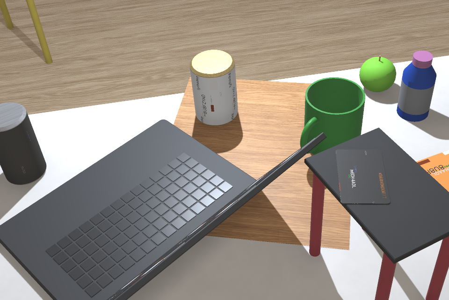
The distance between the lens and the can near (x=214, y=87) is 98.6 cm.
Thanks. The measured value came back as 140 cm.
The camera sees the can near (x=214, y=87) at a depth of 140 cm.
